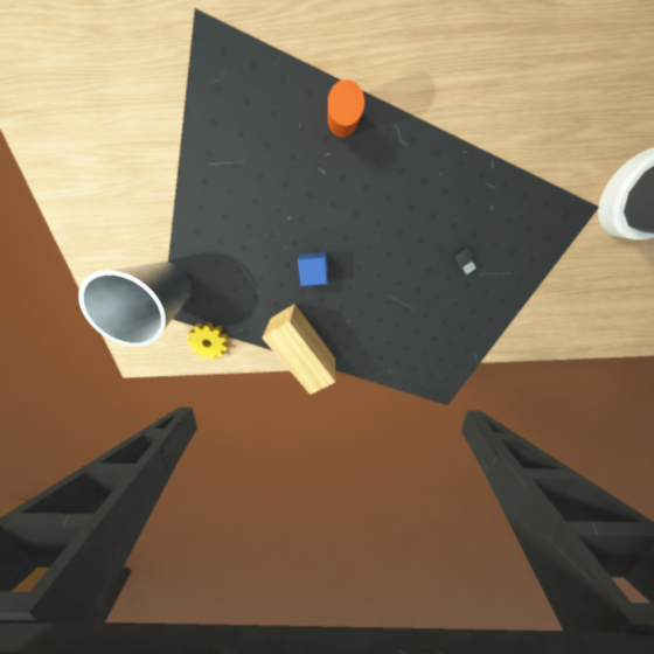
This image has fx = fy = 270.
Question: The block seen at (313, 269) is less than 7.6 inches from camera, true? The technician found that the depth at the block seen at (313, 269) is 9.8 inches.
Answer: No

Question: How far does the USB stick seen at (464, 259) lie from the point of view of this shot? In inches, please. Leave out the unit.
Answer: 10.3

